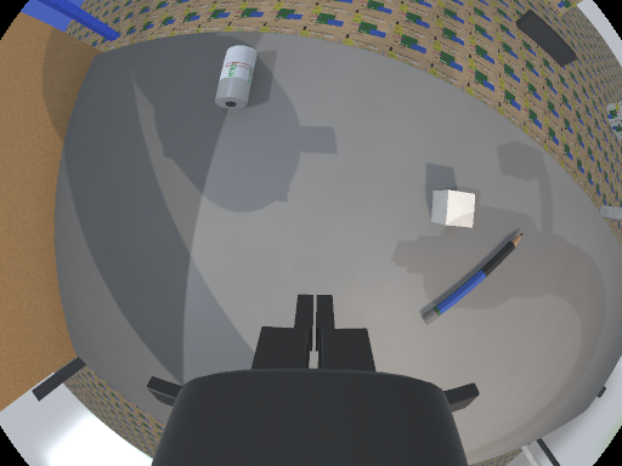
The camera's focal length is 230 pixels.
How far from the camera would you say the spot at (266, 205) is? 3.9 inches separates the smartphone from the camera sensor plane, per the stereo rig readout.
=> Maybe 6.8 inches.
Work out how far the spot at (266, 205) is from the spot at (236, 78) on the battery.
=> I'd say 4.1 inches.
